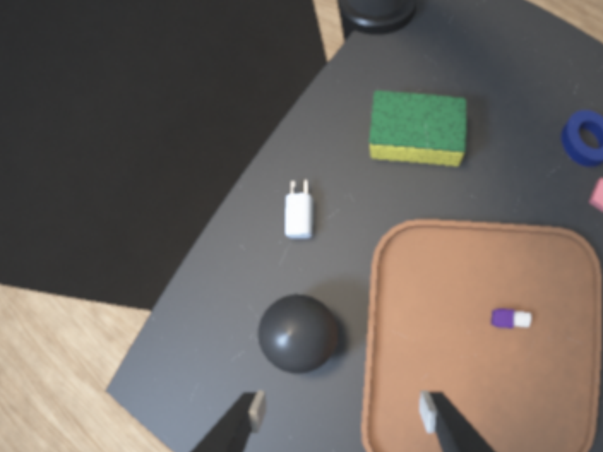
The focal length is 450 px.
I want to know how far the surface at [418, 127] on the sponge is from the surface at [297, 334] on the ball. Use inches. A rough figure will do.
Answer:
8
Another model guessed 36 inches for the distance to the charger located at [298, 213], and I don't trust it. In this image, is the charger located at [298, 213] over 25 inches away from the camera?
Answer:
No.
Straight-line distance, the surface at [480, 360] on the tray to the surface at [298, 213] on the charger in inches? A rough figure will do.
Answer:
8
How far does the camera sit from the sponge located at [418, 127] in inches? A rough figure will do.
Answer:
15
